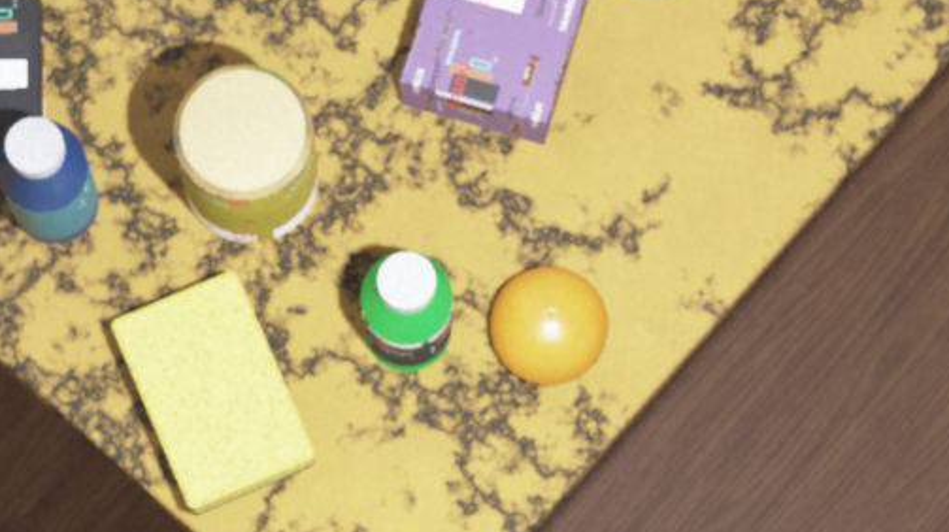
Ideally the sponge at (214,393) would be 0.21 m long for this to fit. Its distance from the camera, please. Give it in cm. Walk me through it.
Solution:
True span: about 11.5 cm
Endpoints: (173, 297), (255, 489)
Span in pixels = sqrt((255 - 173)^2 + (489 - 297)^2) = 209 px
Focal length: about 4120 px
Depth = focal length * true span / span in pixels = 4120 * 11.5 / 209 = 226.7 cm
